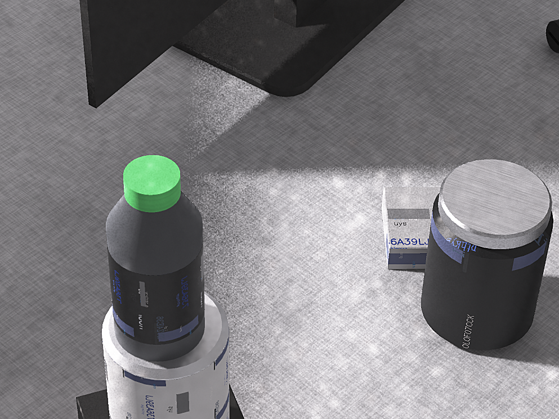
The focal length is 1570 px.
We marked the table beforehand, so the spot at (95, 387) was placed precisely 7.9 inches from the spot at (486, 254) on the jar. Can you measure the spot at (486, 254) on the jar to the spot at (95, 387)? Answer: Going straight from the spot at (486, 254) on the jar to the spot at (95, 387) covers 7.9 inches.
